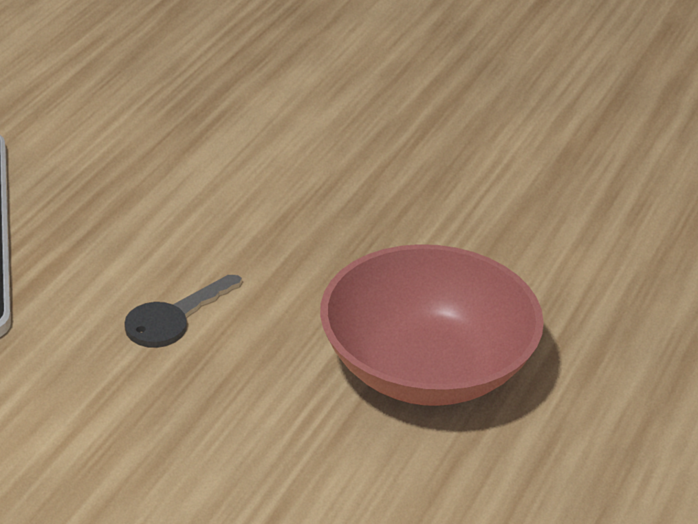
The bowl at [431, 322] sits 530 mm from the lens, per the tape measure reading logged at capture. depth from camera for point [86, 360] 514 mm.
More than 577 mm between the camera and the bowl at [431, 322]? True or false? False.
